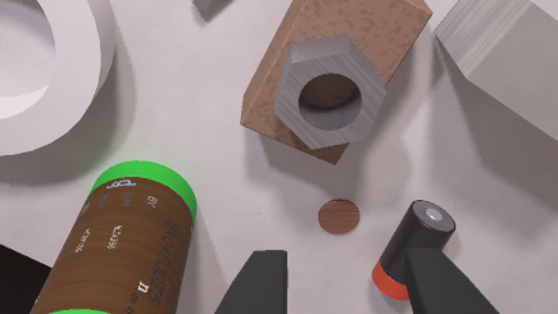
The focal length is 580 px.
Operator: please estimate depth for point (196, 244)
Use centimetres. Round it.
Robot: 33 cm.
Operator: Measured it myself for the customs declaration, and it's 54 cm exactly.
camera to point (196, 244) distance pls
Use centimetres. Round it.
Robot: That's 54 cm.
